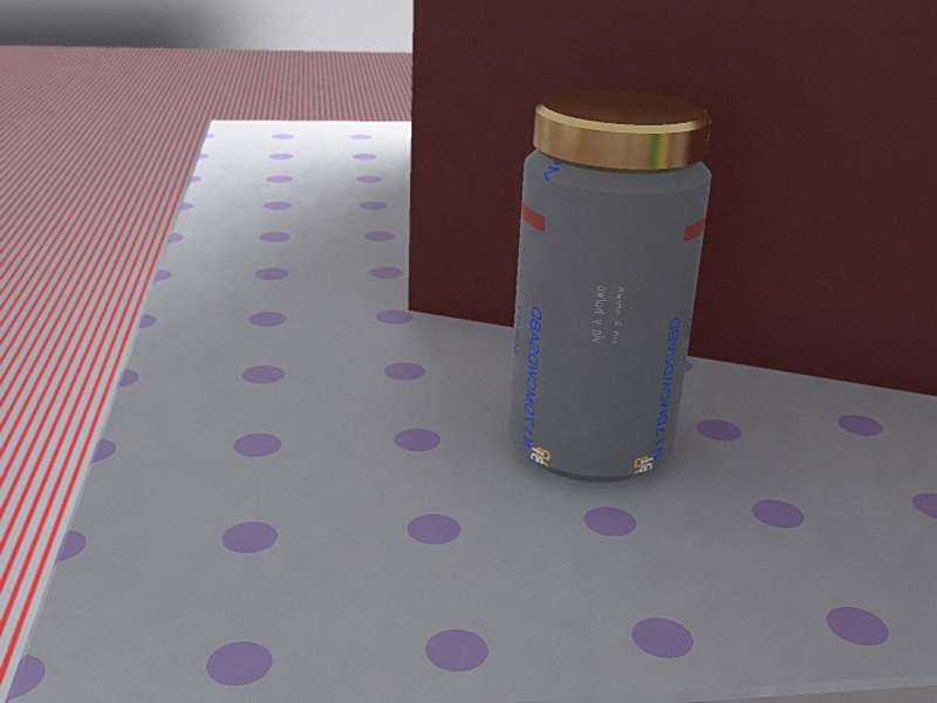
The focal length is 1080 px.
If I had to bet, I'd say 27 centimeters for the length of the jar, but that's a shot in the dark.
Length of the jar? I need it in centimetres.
13.2 centimeters
